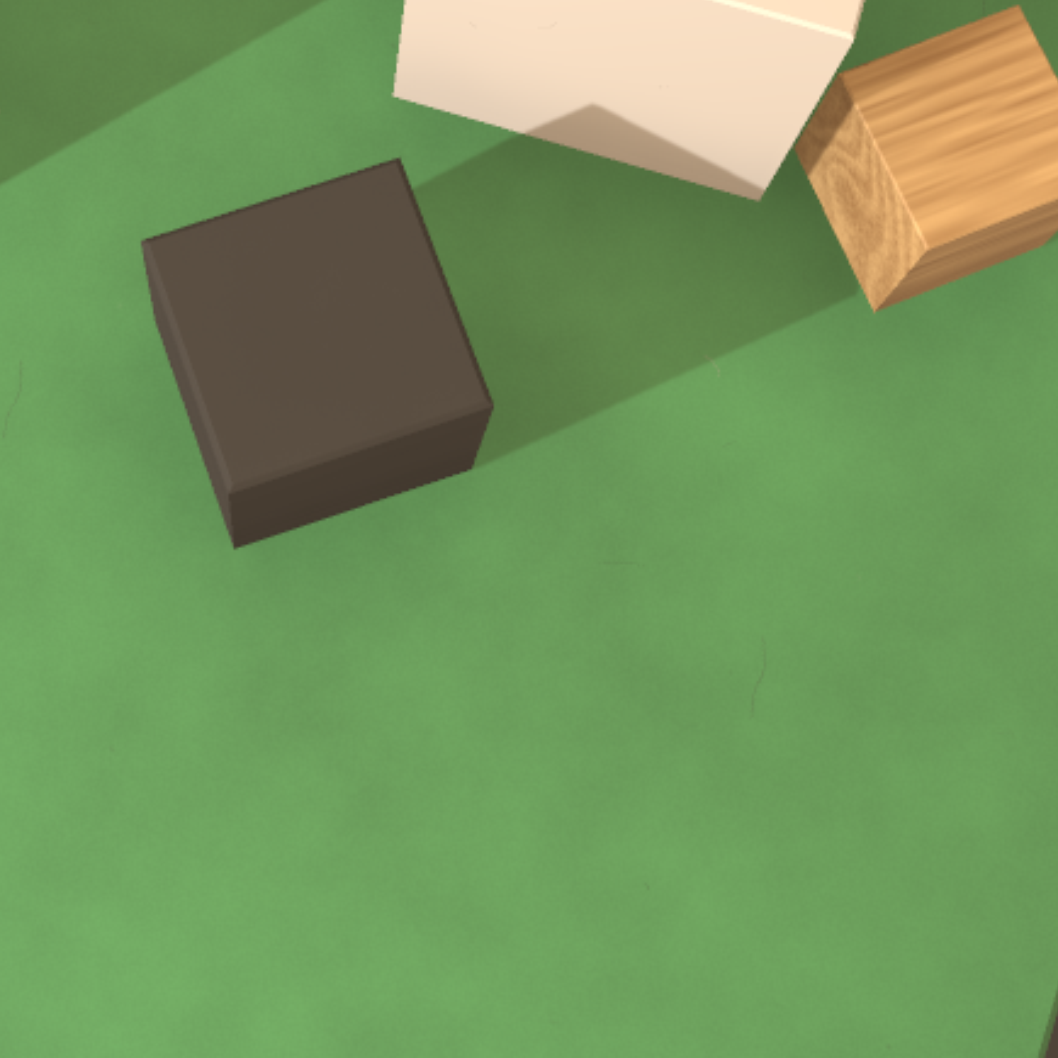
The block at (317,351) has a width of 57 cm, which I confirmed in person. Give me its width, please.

It looks closer to 57 mm, so I'd double-check that 57 cm.

